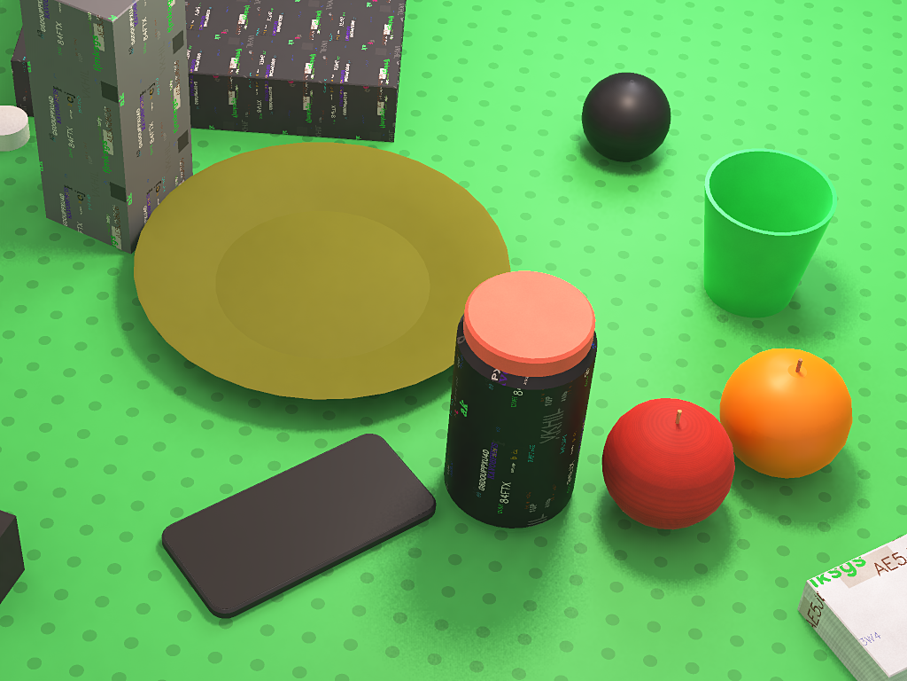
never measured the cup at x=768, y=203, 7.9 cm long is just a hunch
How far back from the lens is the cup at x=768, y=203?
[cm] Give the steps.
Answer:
Real size ≈ 11.5 cm
Endpoints: (769, 316), (771, 149)
Size in pixels = √((771 - 769)² + (316 - 149)²) = 167 px
Focal length ≈ 1860 px
Depth = focal length · real size / size in pixels = 1860 · 11.5 / 167 = 128.1 cm
